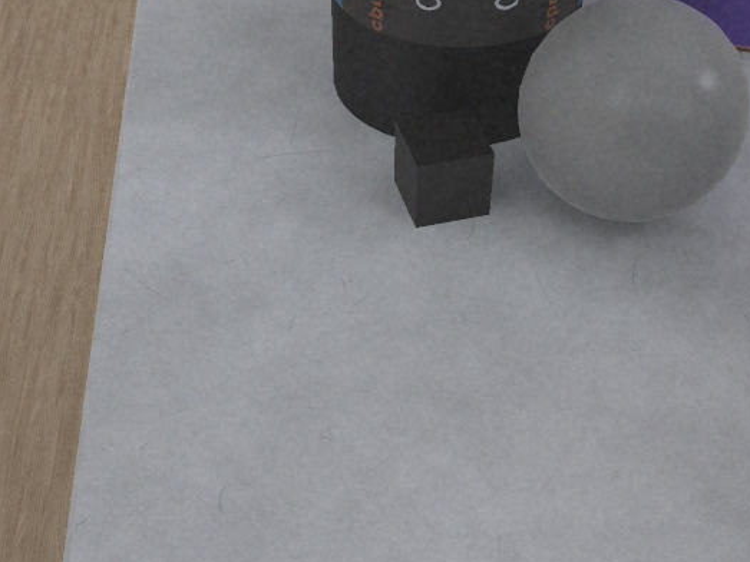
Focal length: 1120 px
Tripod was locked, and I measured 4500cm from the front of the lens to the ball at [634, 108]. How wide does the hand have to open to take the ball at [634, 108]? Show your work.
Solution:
4500cm can't be right, so I'll go by the picture.
Distance from the camera ≈ 32.6 cm
Endpoints: (524, 144), (744, 71)
Size in pixels = √((744 - 524)² + (144 - 71)²) = 232 px
Real size = distance from the camera · size in pixels / focal length = 32.6 · 232 / 1120 = 6.8 cm
